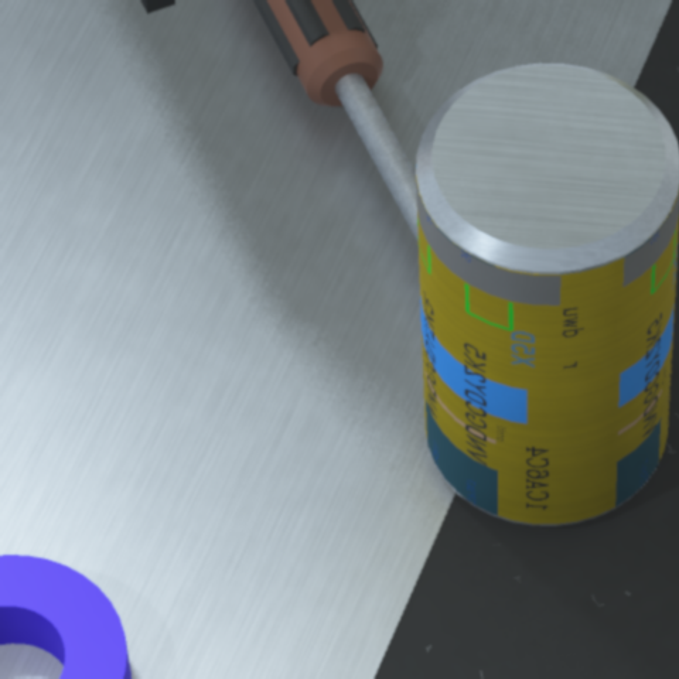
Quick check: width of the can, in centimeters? About 6 cm
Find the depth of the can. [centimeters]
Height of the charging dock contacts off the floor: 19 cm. About 94 cm
